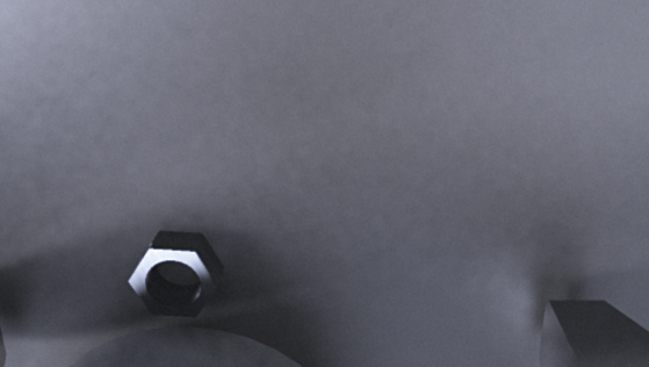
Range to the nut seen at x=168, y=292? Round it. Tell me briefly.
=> The camera depth at the nut seen at x=168, y=292 is 10cm.
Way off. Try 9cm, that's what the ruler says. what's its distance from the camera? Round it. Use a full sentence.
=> The camera is separated from the nut seen at x=168, y=292 by 9cm.
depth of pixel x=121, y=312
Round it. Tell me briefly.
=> Pixel x=121, y=312 sits 9cm from the camera.
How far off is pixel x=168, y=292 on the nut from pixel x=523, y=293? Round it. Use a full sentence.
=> Measured point to point, pixel x=168, y=292 on the nut and pixel x=523, y=293 are 4cm apart.
